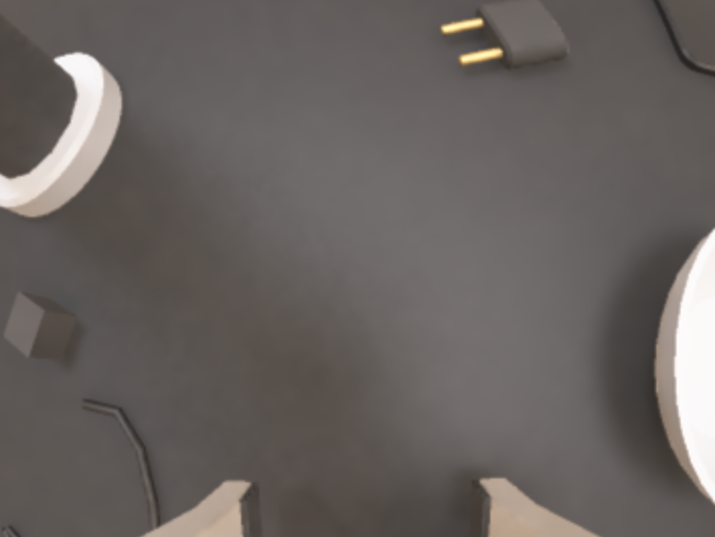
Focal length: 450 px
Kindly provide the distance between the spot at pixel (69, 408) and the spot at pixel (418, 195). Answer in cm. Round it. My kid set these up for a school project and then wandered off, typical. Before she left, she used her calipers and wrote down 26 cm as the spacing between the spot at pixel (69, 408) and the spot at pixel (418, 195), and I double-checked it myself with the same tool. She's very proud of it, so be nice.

26 cm.

